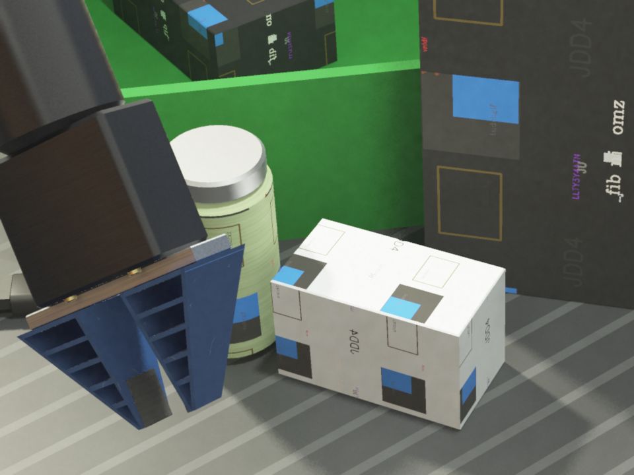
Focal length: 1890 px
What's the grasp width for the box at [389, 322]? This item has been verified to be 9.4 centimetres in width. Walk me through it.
Physical span ≈ 9.4 cm (as stated)
So the width is 9.4 cm.
